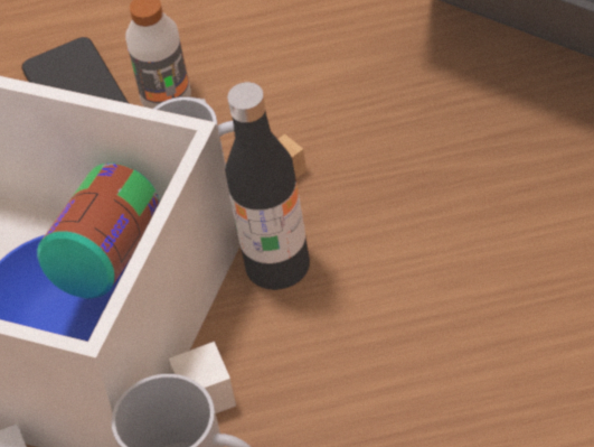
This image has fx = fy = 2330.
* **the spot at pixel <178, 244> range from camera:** 200 centimetres
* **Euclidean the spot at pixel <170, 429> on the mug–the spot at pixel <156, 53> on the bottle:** 39 centimetres
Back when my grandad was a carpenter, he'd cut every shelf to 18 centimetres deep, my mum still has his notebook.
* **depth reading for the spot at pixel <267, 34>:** 232 centimetres
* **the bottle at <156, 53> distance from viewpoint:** 220 centimetres
